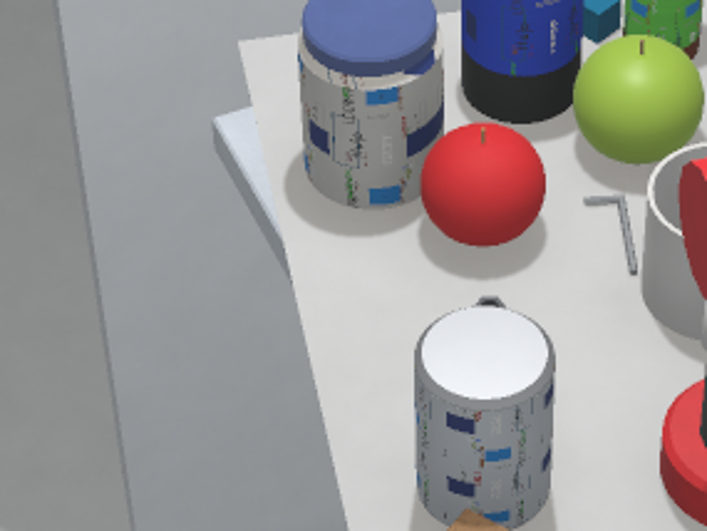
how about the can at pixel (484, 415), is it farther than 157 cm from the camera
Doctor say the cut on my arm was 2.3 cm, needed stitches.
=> No
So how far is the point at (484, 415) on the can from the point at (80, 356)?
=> Roughly 149 cm
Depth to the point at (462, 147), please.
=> Roughly 152 cm
